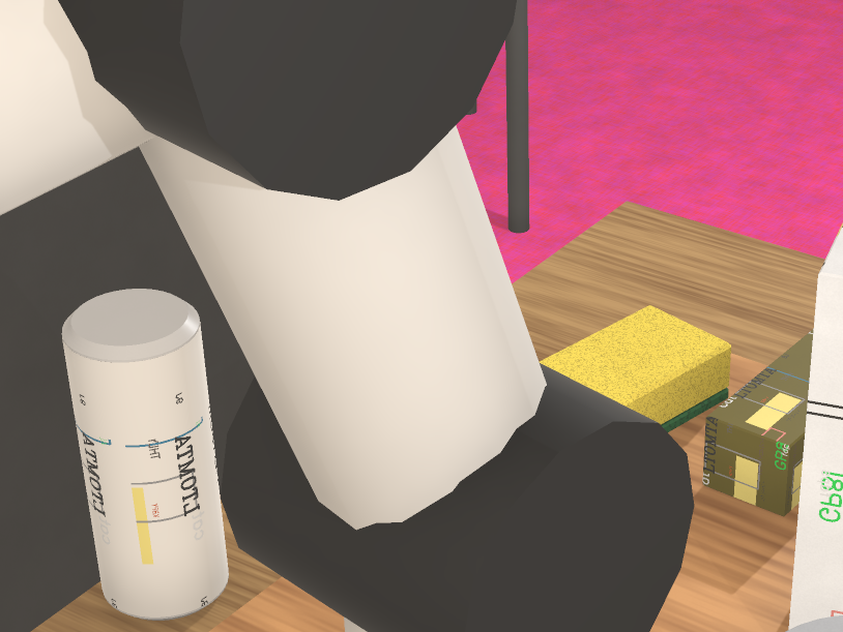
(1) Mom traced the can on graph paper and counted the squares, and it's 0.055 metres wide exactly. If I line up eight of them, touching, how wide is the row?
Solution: 0.44 metres.
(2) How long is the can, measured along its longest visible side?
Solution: Approx. 0.149 metres.
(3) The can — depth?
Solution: Approx. 0.848 metres.
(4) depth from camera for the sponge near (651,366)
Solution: Approx. 1.022 metres.
